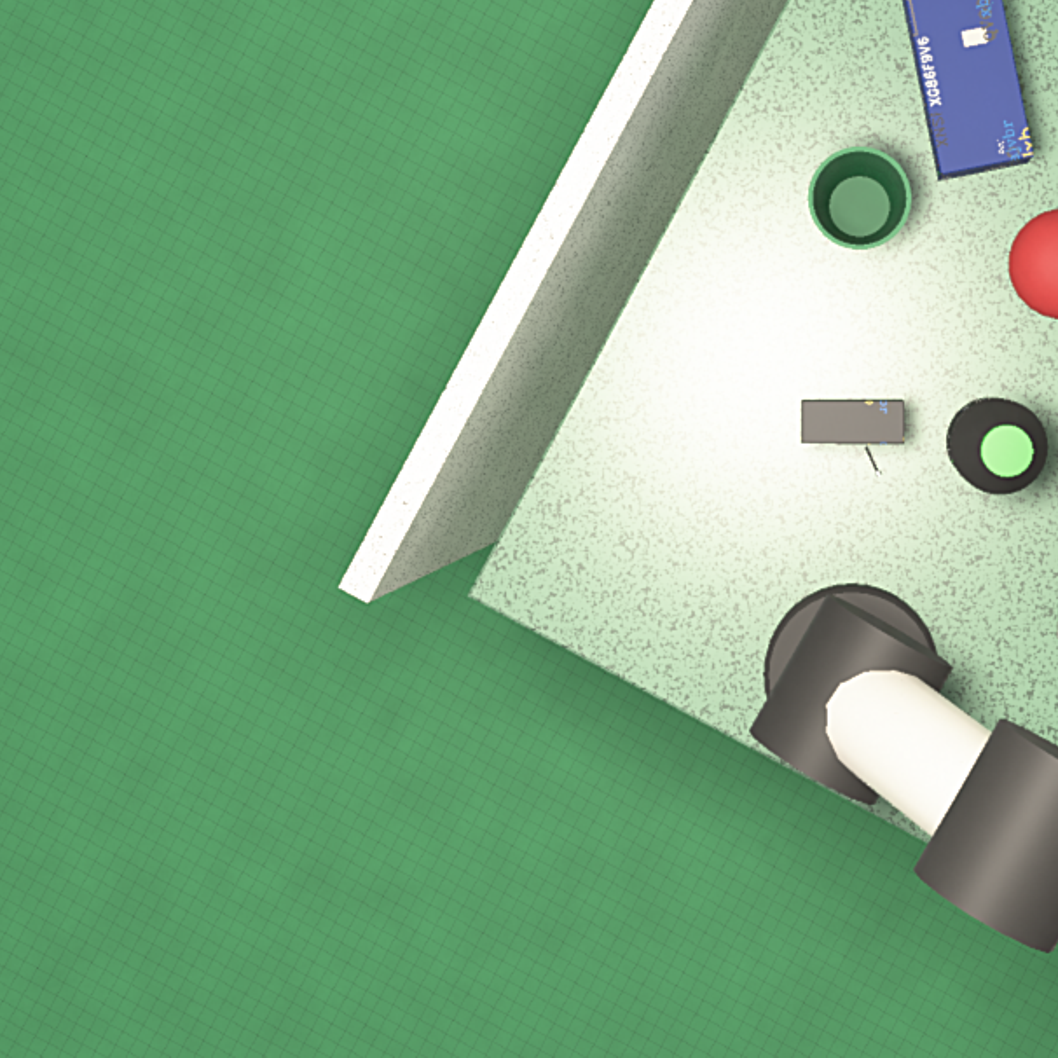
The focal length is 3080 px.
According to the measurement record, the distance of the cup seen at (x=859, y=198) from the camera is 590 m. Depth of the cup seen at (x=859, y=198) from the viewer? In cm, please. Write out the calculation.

590 m can't be right, so I'll go by the picture.
Physical size ≈ 6.6 cm
Edges: (809, 198), (910, 198)
Size in pixels = 910 - 809 = 101 px
Distance = focal length · physical size / size in pixels = 3080 · 6.6 / 101 = 201.3 cm
